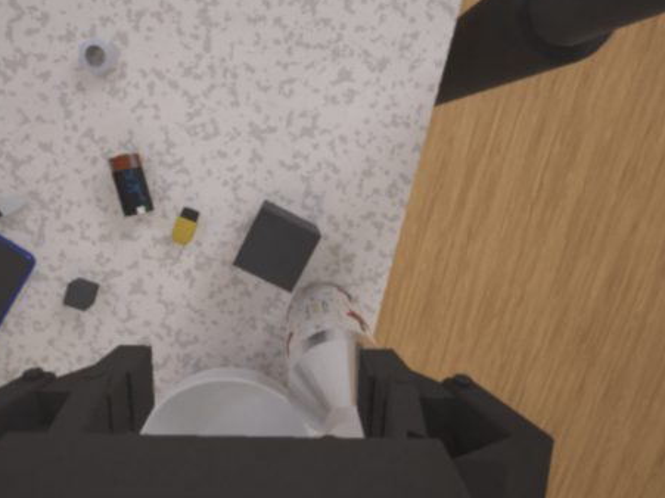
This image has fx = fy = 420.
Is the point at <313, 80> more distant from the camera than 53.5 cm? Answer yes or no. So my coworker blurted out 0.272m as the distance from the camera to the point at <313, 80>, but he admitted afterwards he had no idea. no
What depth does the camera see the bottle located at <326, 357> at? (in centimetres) 26.2
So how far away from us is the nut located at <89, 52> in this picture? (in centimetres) 31.8
